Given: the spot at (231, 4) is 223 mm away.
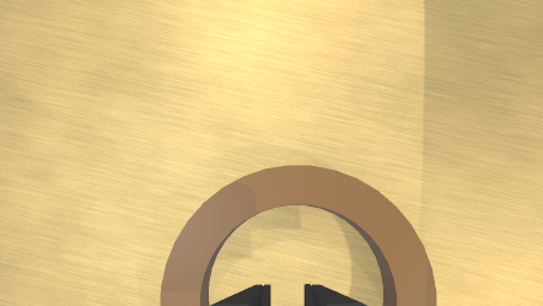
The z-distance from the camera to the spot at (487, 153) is 213 mm.
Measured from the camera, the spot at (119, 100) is 218 mm away.
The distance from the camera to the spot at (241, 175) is 213 mm.
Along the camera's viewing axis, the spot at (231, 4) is 223 mm out.
